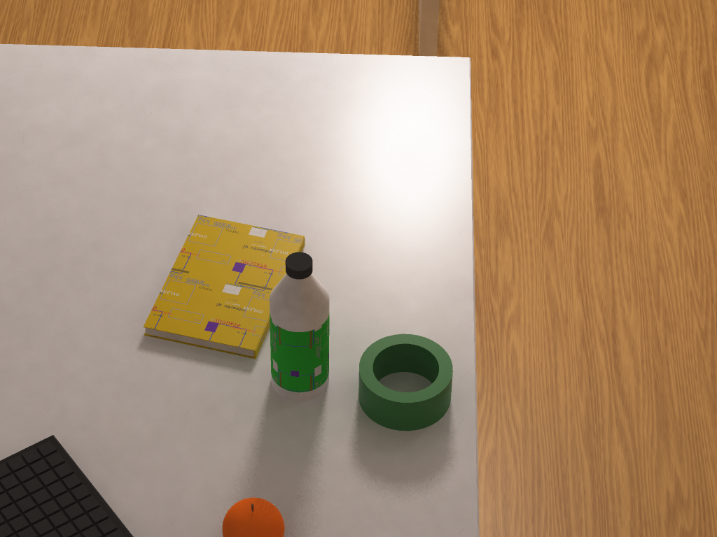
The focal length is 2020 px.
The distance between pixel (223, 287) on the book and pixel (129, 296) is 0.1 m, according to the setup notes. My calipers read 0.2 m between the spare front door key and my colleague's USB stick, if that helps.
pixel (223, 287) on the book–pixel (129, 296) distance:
0.1 m.
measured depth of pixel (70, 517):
1.9 m.
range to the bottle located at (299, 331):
2 m.
